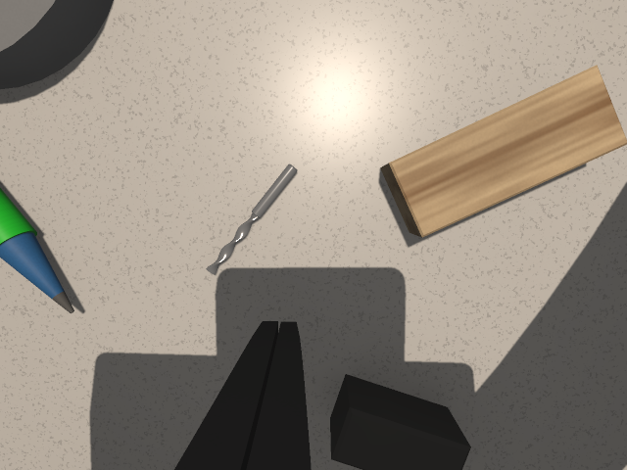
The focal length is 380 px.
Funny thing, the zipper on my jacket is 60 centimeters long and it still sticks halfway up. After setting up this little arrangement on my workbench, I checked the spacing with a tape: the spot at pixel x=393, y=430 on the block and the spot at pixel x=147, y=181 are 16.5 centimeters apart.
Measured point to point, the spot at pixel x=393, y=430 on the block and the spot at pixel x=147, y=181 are 16.5 centimeters apart.
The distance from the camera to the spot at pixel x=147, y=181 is 19.3 centimeters.
